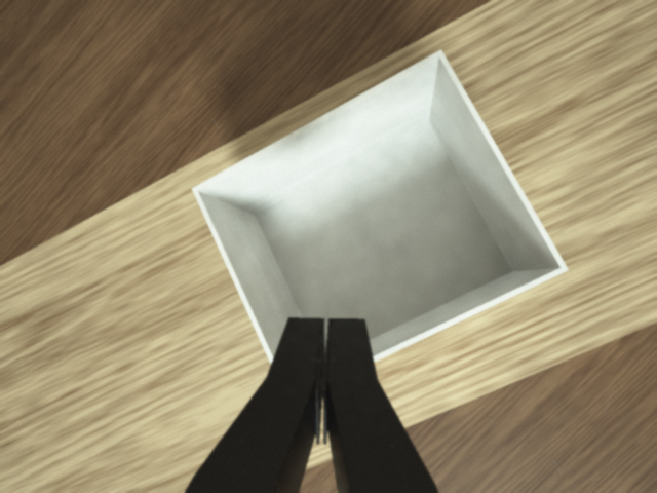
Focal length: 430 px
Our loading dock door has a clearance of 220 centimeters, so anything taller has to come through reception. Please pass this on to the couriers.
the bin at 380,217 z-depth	28 centimeters
